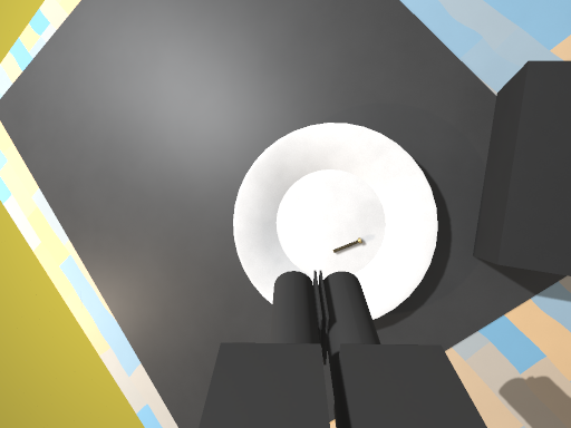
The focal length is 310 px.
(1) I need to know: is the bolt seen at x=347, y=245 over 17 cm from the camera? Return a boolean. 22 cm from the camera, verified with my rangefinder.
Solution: true
